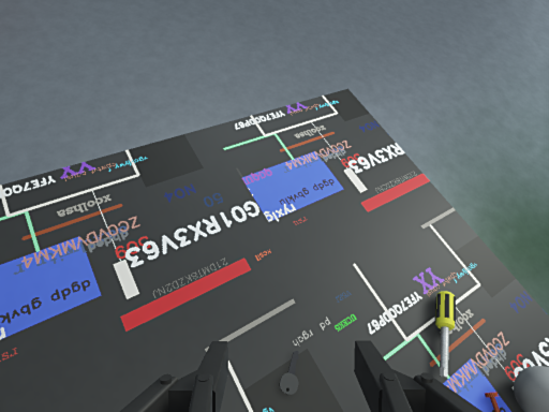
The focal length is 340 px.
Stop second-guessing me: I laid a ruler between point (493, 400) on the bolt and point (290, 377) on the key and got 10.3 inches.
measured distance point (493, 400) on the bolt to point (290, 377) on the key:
10.3 inches
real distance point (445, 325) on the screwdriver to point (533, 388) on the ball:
4.3 inches
